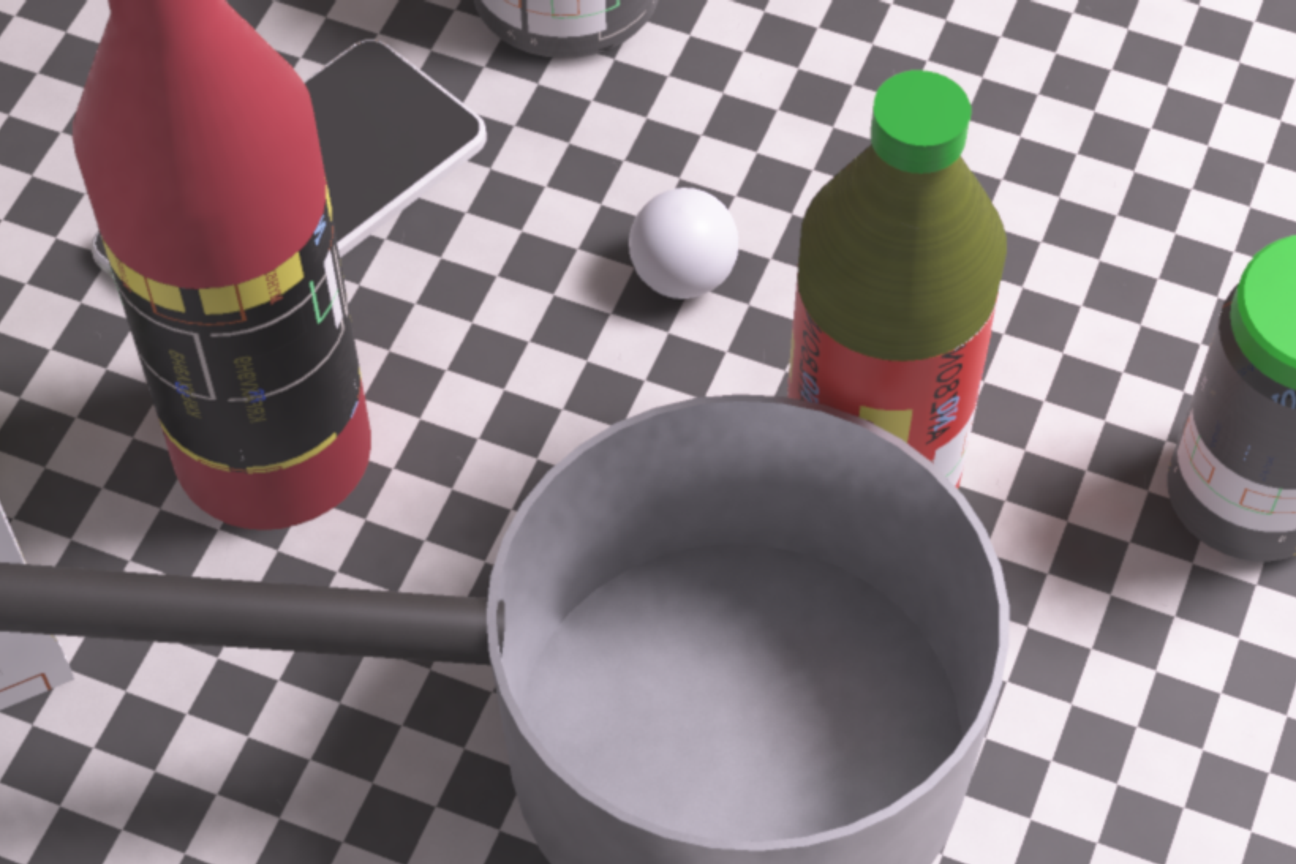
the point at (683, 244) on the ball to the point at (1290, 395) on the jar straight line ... 244 millimeters.
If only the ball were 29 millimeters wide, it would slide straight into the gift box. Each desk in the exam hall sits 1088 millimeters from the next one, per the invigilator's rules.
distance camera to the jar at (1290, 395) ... 829 millimeters.
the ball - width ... 42 millimeters.
